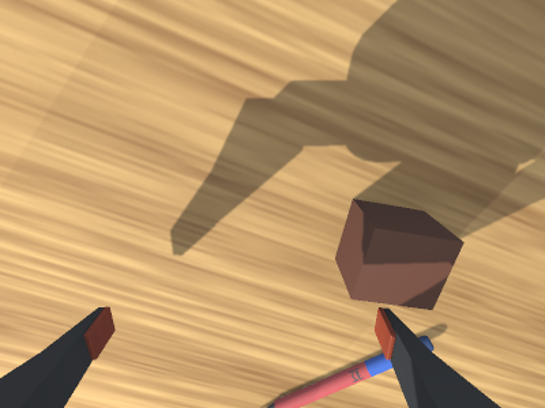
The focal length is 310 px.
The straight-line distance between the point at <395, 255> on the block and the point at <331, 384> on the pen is 3.6in.
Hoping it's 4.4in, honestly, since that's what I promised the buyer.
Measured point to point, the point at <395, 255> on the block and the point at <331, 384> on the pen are 3.6in apart.
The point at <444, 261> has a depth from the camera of 4in.
